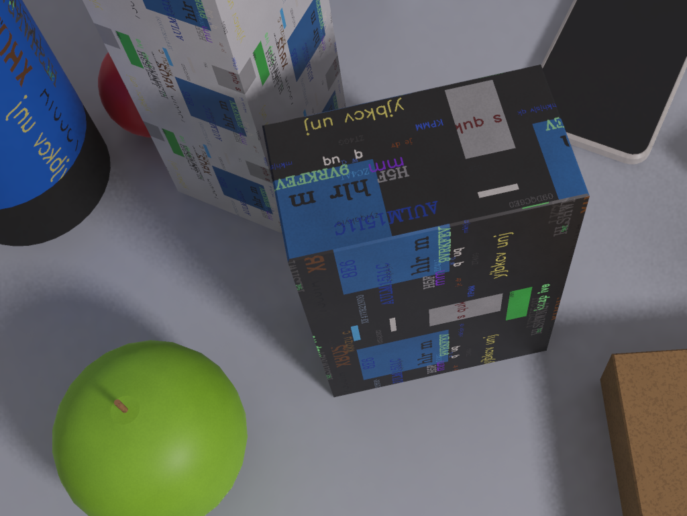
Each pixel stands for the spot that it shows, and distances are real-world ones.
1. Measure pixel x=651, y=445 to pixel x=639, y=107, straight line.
Just about 7.6 in.
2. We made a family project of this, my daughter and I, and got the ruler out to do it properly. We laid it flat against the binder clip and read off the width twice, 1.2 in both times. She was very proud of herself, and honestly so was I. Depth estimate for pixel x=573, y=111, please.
I'd estimate 19.7 in.
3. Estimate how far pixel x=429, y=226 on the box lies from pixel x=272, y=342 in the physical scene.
That's roughly 6.7 in.
